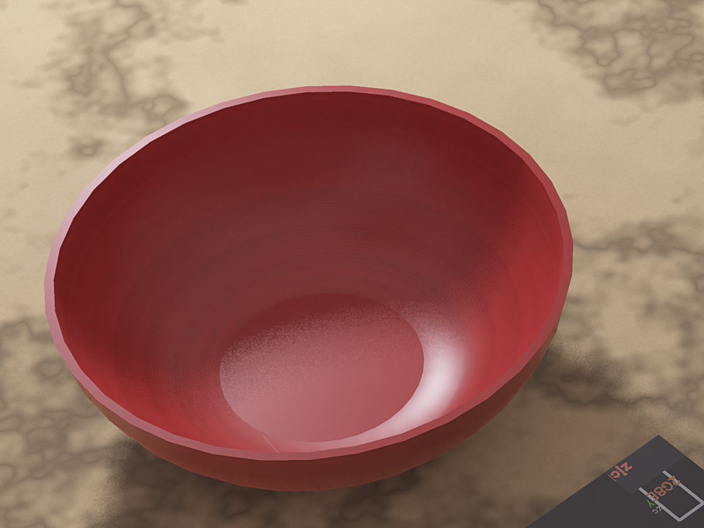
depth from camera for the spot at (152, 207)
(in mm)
986

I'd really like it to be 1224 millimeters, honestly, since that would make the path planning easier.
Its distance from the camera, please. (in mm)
986

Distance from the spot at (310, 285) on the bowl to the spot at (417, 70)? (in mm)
115

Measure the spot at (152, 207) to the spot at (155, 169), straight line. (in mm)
13

